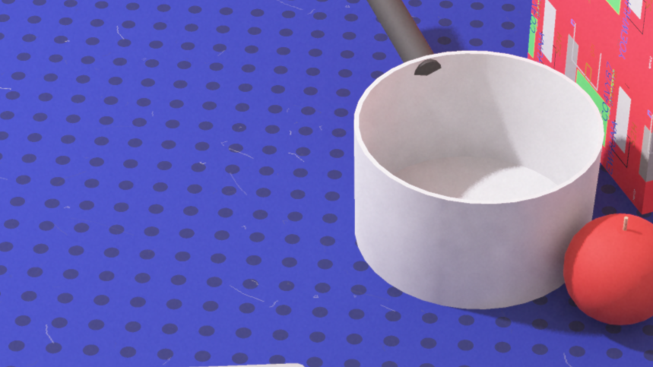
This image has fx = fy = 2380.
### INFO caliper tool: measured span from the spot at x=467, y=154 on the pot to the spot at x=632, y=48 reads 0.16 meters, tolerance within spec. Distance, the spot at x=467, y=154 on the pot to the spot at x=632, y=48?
0.16 meters

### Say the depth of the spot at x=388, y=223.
1.6 meters

